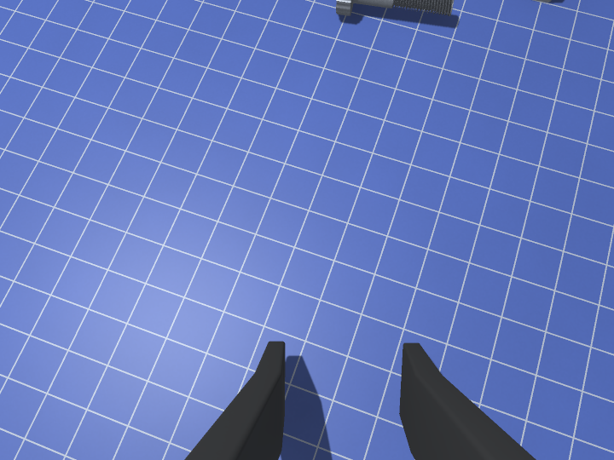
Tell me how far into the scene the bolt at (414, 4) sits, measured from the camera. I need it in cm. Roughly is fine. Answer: 19 centimeters.
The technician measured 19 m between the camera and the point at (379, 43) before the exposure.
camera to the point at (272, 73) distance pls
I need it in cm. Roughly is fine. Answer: 19 centimeters.
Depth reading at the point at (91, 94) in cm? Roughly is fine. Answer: 19 centimeters.
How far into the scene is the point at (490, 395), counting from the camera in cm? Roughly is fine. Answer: 15 centimeters.
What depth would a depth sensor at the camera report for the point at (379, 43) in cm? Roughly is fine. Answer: Roughly 19 centimeters. The 19 m figure must have the wrong number or unit.
